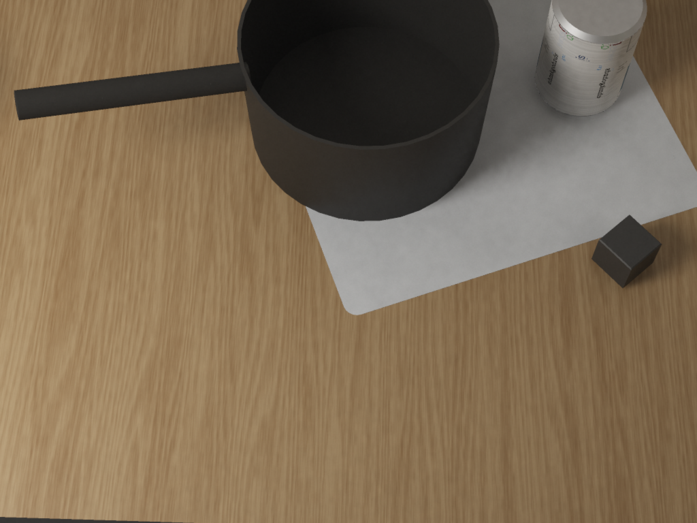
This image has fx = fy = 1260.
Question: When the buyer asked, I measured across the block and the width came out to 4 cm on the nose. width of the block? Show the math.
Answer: Real size ≈ 4.0 cm, as given
Answer: 4.0 cm
